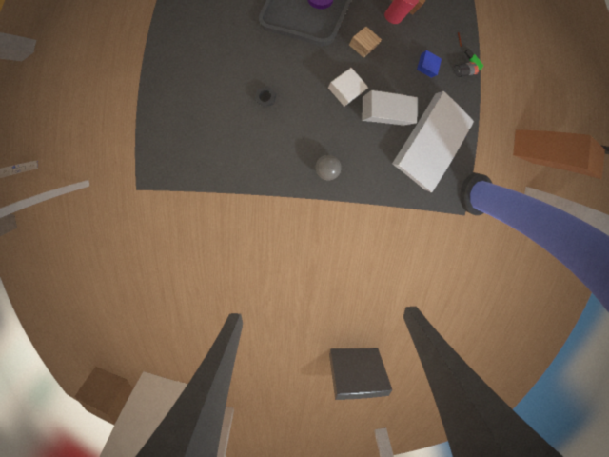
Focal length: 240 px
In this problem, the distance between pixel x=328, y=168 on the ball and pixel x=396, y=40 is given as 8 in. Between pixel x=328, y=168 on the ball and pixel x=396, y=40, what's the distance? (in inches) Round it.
8

